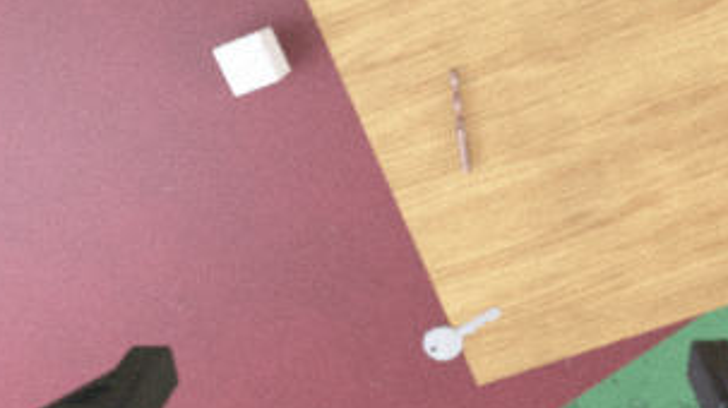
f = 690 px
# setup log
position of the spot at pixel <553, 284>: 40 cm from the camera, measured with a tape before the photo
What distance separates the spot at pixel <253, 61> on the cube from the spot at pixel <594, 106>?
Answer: around 18 cm
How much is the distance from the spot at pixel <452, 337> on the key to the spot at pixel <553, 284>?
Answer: around 7 cm
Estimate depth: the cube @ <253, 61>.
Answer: around 35 cm
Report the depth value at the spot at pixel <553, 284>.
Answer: 40 cm
